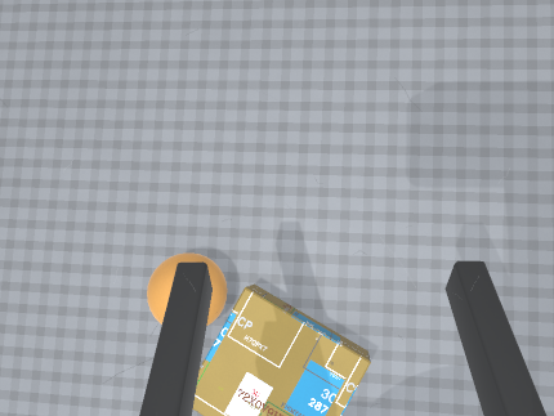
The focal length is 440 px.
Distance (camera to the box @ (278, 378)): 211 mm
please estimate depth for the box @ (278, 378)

211 mm.

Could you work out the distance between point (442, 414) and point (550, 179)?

134 mm.

